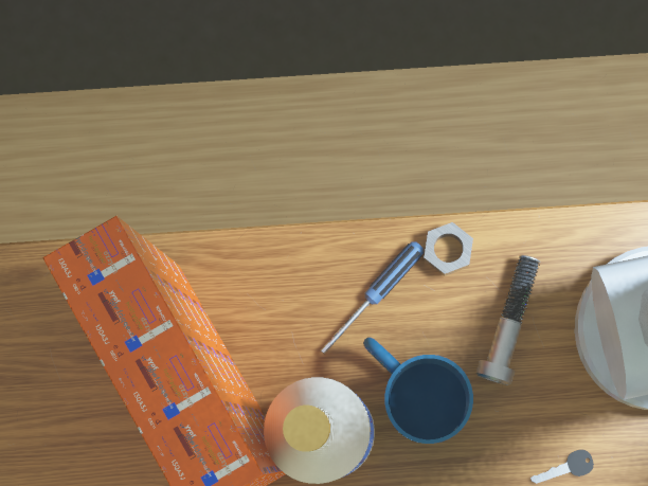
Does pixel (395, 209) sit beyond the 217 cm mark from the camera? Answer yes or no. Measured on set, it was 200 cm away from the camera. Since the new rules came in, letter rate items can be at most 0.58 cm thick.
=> No
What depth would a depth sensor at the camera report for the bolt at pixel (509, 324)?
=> Approx. 114 cm
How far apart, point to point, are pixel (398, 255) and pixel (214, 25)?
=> Approx. 69 cm
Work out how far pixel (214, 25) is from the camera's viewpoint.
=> Approx. 178 cm
